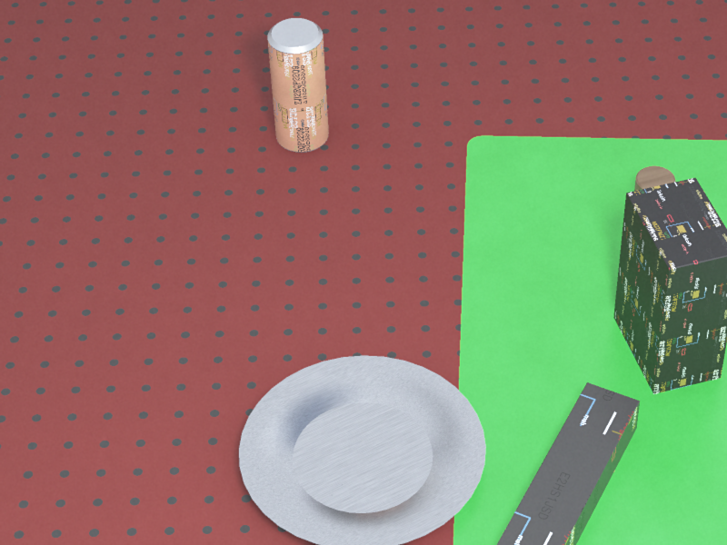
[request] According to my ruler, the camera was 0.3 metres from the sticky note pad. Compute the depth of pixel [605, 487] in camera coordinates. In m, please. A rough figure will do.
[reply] 1.5 metres.
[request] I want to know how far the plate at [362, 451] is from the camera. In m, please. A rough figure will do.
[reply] 1.5 metres.
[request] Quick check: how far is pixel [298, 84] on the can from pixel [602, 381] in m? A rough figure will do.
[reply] 0.4 metres.
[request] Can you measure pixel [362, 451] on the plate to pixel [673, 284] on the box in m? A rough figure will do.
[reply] 0.3 metres.
